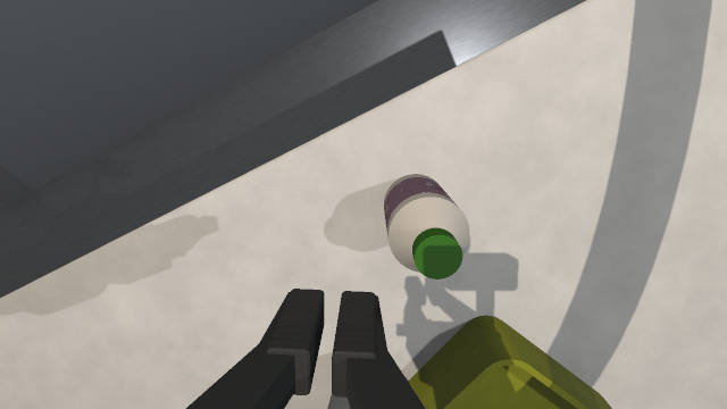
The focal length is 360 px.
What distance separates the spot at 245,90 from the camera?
About 119.7 cm.

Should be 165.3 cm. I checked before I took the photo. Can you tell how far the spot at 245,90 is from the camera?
165.3 cm.

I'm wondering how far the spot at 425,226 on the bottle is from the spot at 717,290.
About 47.8 cm.

